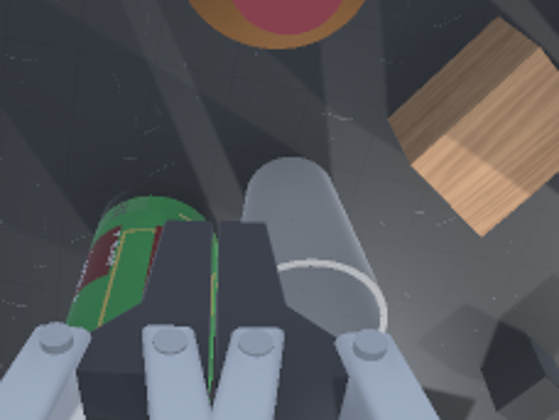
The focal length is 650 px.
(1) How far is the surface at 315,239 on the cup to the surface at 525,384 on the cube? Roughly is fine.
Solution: Roughly 22 cm in a straight line.
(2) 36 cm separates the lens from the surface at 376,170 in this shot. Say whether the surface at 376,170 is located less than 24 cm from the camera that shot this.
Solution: No
